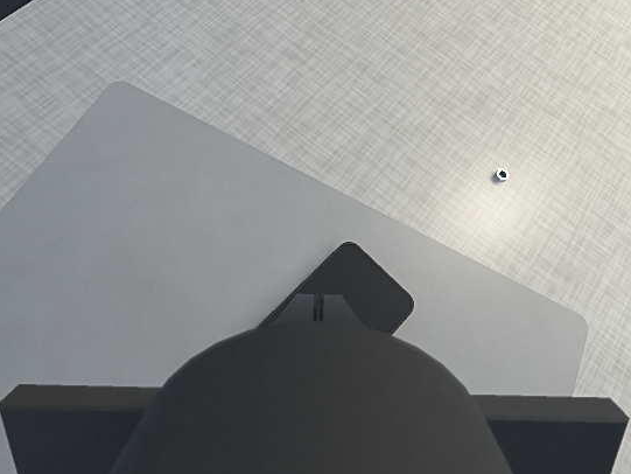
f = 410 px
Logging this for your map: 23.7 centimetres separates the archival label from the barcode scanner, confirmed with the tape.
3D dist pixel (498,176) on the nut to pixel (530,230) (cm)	5
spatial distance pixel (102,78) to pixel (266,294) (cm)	20.9
